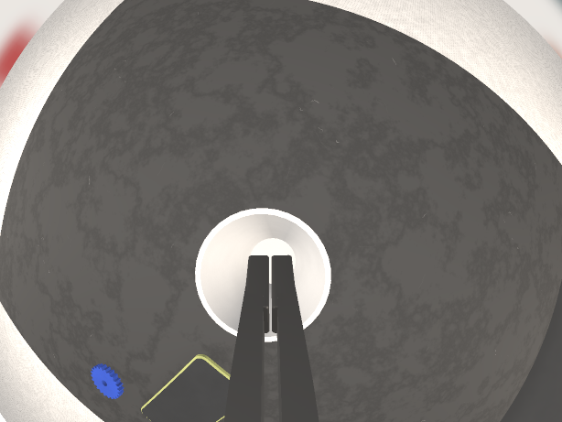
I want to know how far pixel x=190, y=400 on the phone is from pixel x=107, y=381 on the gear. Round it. 13 cm
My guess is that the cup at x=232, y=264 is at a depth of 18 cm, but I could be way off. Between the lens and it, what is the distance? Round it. 17 cm
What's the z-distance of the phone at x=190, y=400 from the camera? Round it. 19 cm
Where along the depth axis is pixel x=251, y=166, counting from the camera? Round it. 23 cm
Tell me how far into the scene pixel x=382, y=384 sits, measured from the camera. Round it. 20 cm
